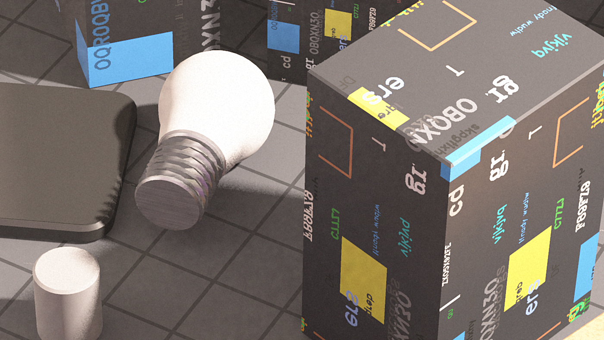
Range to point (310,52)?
~933 mm
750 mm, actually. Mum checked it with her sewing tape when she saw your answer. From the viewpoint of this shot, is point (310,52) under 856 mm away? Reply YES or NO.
YES
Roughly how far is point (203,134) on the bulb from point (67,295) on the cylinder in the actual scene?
~69 mm
